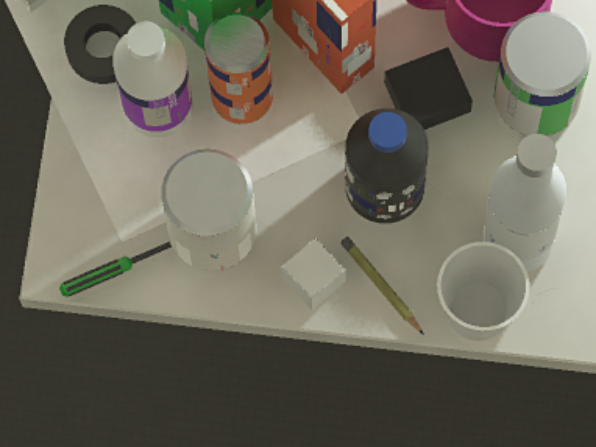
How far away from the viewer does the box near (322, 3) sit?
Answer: I'd estimate 7 feet.
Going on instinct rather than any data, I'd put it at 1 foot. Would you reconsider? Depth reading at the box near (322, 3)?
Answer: 7 feet or so.
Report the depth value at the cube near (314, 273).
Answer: About 7 feet from the camera.
